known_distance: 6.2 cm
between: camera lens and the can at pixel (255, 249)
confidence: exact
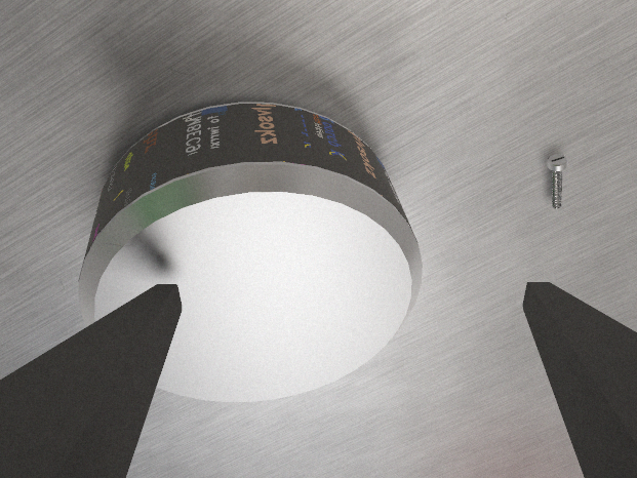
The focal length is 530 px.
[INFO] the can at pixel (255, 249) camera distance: 6.2 cm.
